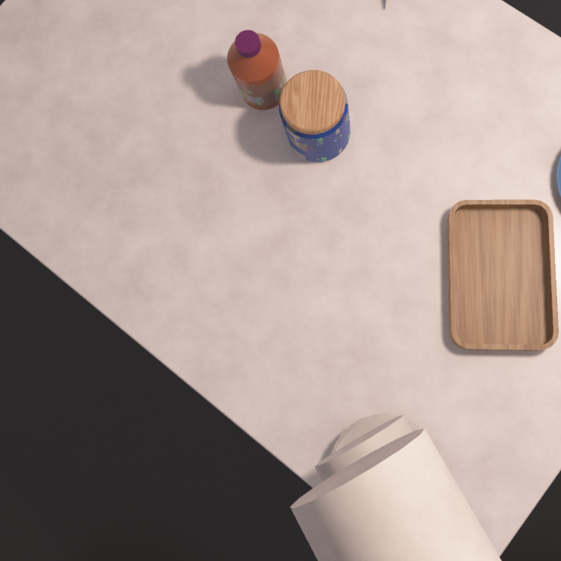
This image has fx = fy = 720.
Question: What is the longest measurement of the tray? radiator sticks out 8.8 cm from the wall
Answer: It measures roughly 18.7 cm.

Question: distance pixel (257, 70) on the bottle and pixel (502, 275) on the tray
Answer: Close to 40.1 cm.

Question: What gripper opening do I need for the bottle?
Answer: roughly 6.2 cm

